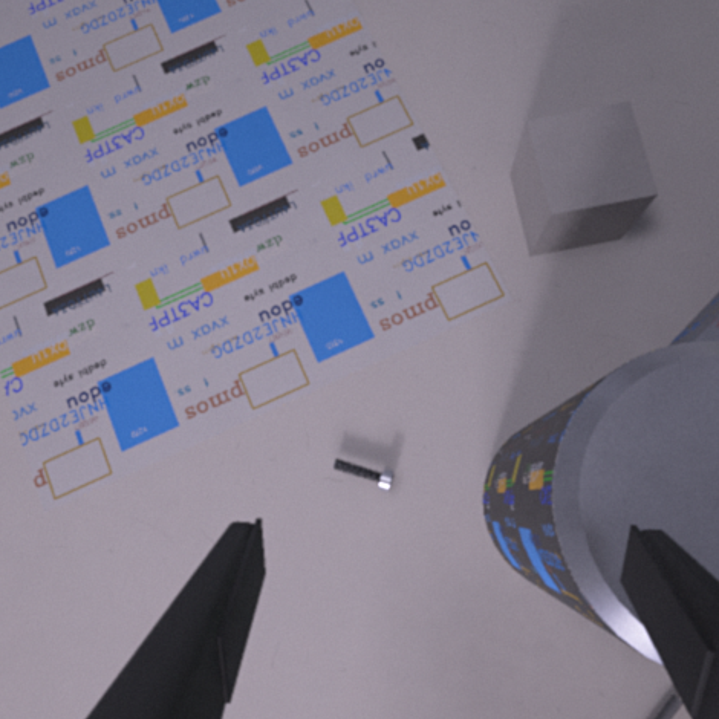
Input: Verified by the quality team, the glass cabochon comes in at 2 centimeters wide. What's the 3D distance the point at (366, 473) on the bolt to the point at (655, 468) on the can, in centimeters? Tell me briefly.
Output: Just about 13.2 centimetres.
